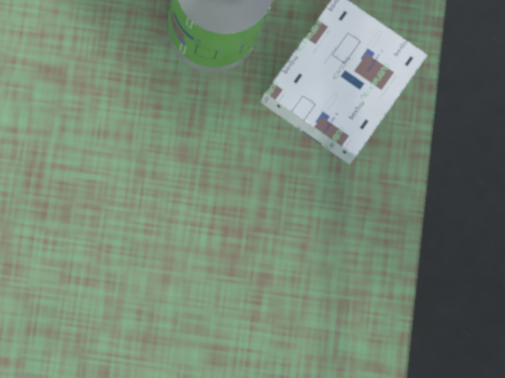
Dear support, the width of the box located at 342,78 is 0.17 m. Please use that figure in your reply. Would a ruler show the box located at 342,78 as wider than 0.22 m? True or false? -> False
